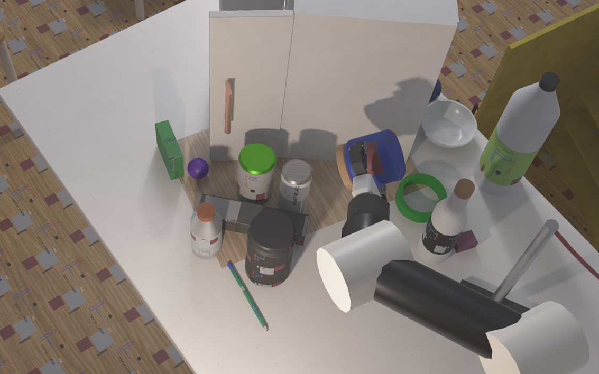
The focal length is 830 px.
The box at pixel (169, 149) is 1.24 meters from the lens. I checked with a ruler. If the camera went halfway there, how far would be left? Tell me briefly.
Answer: It works out to 0.62 meters.
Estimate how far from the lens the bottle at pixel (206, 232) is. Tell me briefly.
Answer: In camera coordinates, the bottle at pixel (206, 232) has a depth of 1.15 meters.
